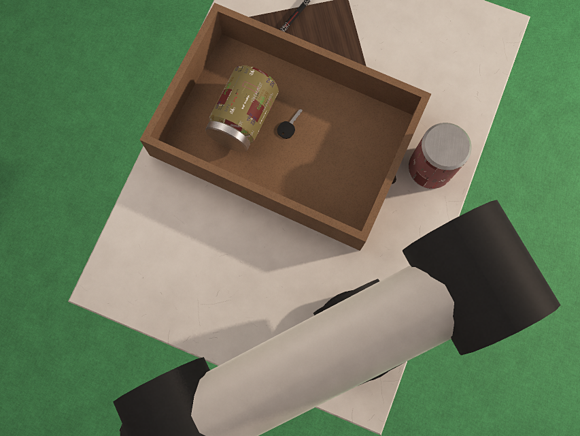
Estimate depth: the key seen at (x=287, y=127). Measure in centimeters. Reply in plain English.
In camera coordinates, the key seen at (x=287, y=127) has a depth of 105.3 cm.

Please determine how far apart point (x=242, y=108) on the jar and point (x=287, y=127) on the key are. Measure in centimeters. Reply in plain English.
A straight line from point (x=242, y=108) on the jar to point (x=287, y=127) on the key would be 10.4 cm long.

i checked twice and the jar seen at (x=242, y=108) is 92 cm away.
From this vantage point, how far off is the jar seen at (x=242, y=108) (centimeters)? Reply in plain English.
The depth of the jar seen at (x=242, y=108) is 92 cm.

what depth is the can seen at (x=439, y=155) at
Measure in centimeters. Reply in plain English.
The distance from the camera to the can seen at (x=439, y=155) is 87.9 cm.

